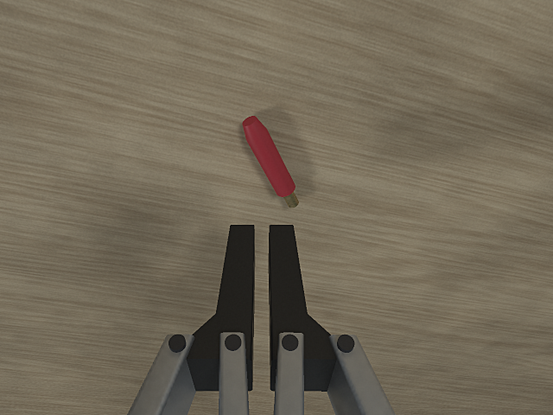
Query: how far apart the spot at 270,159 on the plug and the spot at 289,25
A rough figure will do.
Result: 0.05 m
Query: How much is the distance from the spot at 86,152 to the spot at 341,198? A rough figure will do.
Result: 0.12 m
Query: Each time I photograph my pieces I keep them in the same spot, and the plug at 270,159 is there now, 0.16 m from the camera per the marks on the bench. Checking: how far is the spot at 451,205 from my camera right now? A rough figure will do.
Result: 0.2 m
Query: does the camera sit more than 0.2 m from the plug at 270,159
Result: no
